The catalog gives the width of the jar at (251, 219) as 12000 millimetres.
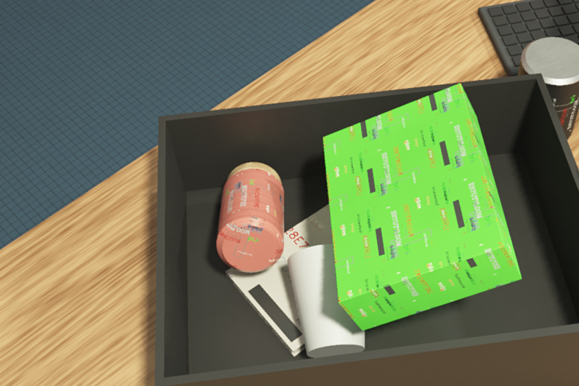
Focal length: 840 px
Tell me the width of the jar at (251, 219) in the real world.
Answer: It looks closer to 62 millimetres, so I'd double-check that 12000 millimetres.
